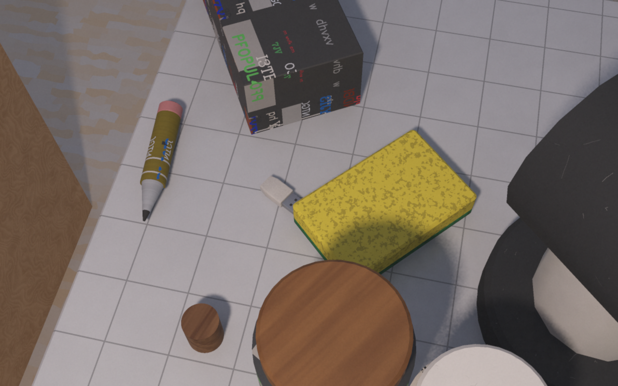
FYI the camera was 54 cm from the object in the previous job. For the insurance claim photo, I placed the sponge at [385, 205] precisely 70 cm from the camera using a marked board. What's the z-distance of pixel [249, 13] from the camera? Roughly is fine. 75 cm
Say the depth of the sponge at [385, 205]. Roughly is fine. 70 cm
